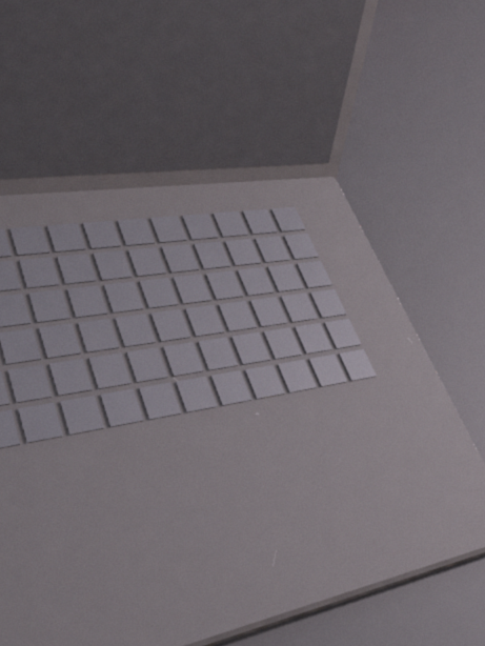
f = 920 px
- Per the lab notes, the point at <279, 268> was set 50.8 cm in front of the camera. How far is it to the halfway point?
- 25.4 cm
